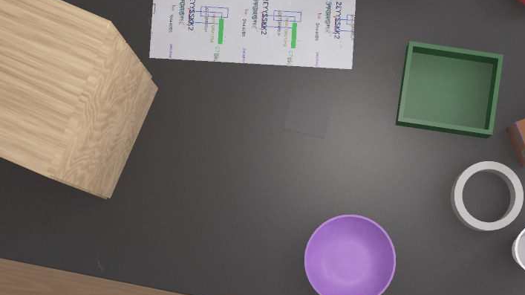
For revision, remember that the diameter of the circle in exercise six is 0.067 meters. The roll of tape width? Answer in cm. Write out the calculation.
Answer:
Depth ≈ 202.3 cm
Opposite edges: (451, 196), (523, 196)
Apparent size = 523 - 451 = 72 px
Focal length ≈ 1430 px
Real size = depth × apparent size / focal length = 202.3 × 72 / 1430 = 10.2 cm
